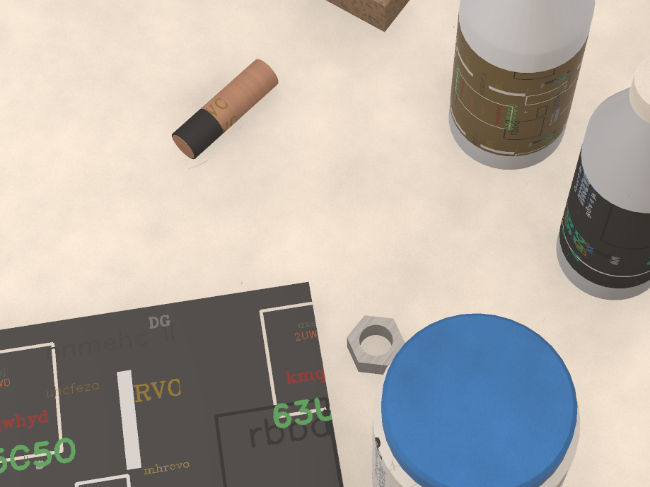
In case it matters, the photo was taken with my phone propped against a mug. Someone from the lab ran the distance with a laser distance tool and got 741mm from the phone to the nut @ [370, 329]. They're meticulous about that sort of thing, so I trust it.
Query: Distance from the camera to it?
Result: It's 741mm, as stated.
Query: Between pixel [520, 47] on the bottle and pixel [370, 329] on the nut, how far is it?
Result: 162mm
